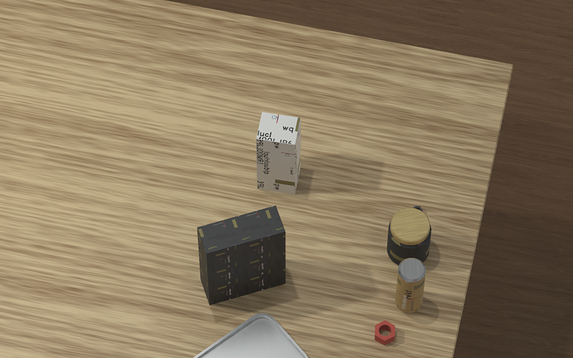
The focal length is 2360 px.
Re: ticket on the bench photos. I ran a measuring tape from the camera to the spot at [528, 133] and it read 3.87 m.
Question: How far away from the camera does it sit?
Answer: 3.87 m from the camera.

